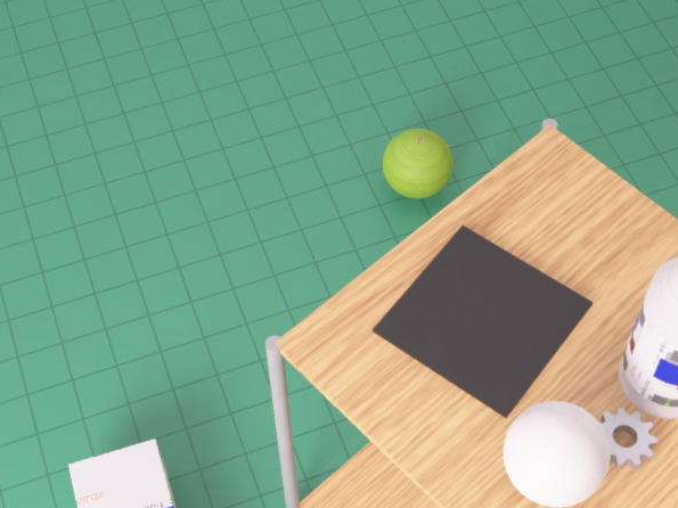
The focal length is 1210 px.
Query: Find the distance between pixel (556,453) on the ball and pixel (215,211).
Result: roughly 554mm
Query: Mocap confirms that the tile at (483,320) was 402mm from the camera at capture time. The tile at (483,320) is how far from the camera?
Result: That's given as 402mm.
